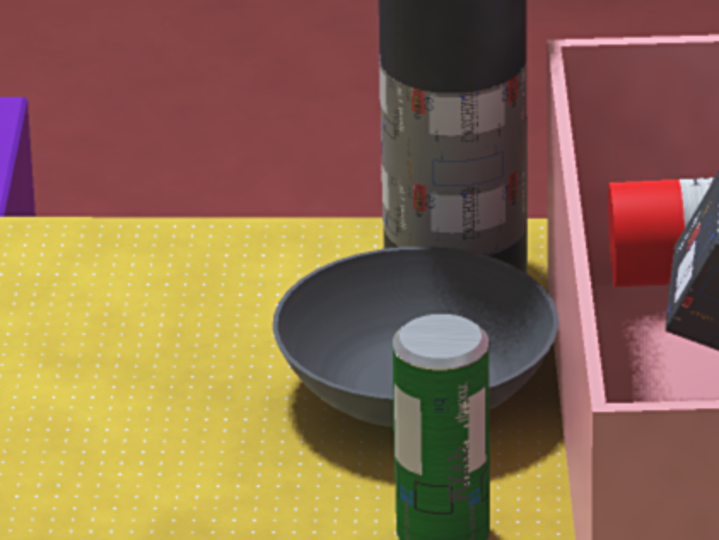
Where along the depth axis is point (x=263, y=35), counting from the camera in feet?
16

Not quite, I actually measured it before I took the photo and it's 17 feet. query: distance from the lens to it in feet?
17

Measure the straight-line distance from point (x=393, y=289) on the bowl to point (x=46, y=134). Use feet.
6.9

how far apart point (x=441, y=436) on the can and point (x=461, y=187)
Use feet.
0.9

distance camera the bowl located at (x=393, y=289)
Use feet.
9.6

